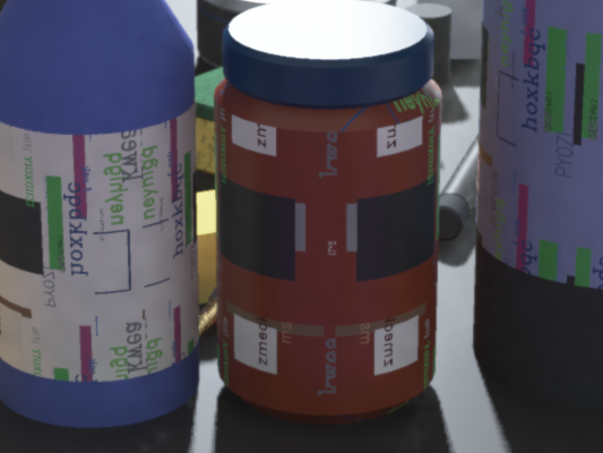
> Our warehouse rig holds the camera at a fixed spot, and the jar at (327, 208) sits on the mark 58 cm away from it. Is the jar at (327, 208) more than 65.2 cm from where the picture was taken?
No.
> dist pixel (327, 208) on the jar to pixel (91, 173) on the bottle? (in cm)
5.6
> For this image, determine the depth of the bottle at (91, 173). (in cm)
58
